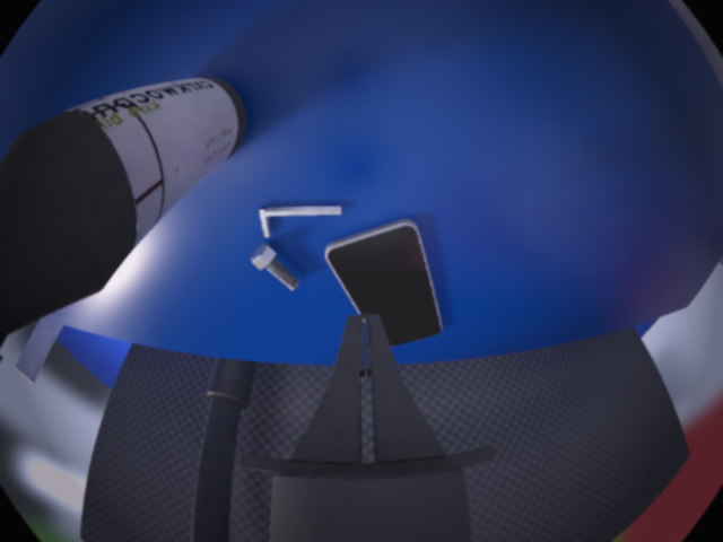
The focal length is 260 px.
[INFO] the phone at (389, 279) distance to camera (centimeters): 23
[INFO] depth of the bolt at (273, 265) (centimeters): 21
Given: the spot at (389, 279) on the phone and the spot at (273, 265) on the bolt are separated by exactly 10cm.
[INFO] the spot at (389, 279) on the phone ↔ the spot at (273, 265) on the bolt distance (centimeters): 10
